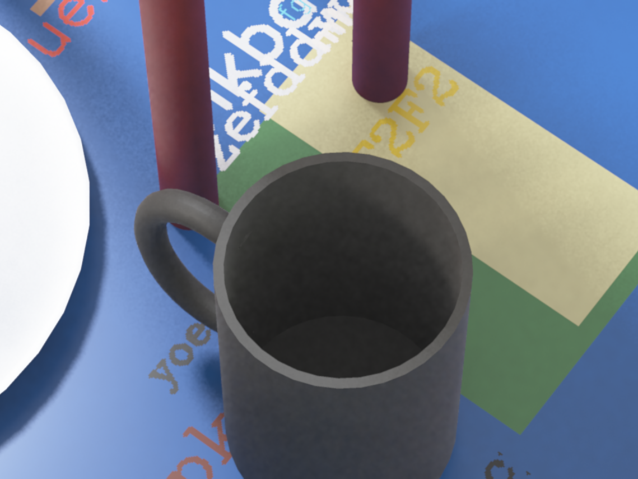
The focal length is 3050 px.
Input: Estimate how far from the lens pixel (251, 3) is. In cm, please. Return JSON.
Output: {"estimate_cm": 103}
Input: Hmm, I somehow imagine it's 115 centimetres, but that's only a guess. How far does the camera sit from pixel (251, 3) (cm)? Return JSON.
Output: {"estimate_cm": 103}
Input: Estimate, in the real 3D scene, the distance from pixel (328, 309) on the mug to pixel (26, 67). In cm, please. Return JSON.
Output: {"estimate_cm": 13}
